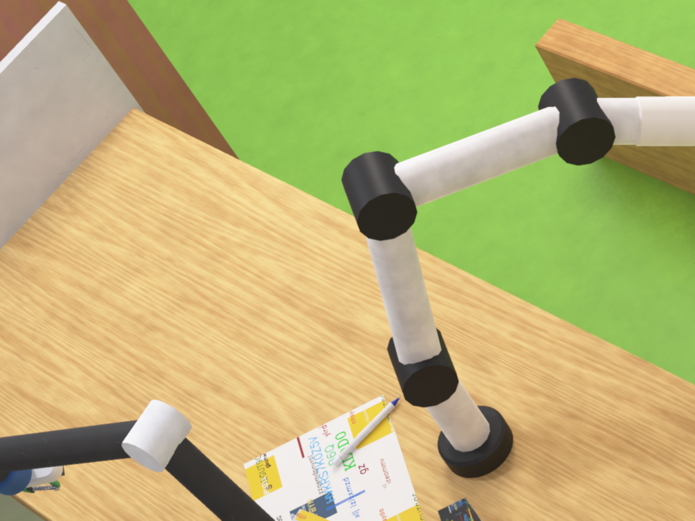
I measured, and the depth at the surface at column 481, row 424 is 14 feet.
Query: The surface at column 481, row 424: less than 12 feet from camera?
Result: No
